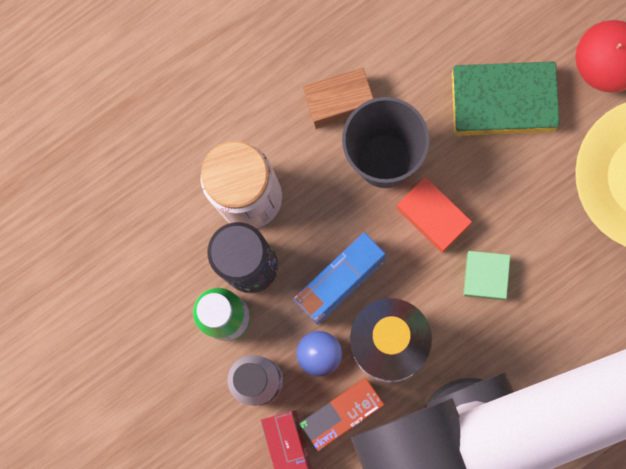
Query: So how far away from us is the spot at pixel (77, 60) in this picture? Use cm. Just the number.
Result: 136
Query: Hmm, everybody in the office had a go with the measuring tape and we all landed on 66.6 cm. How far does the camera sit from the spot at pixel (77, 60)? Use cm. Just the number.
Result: 66.6
